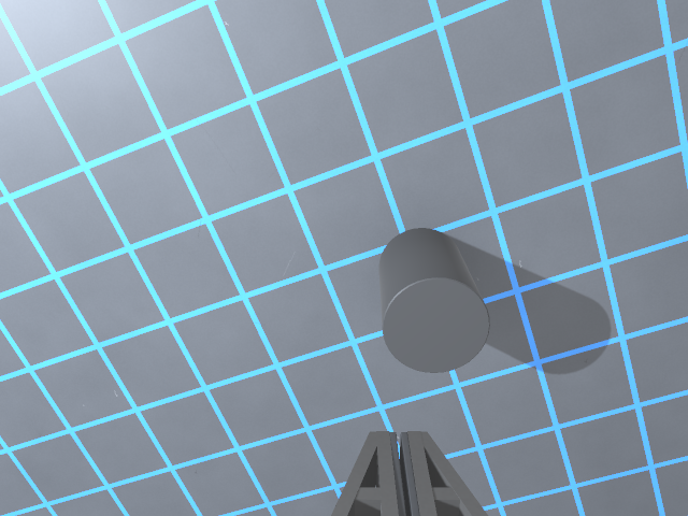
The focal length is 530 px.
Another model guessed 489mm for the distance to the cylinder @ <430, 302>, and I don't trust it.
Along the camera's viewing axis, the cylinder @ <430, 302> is 177mm out.
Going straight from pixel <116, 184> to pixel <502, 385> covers 197mm.
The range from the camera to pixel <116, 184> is 225mm.
